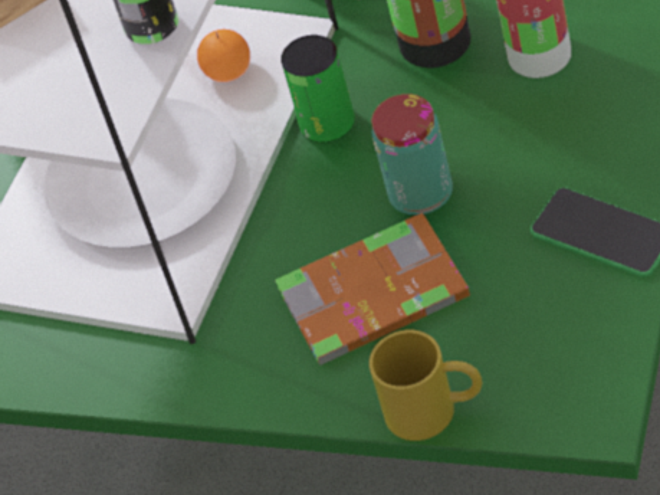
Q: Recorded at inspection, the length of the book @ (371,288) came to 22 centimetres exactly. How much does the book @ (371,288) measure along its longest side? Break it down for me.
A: Physical size ≈ 22.0 cm, as given
There's nothing to calculate: the length is 22.0 cm.
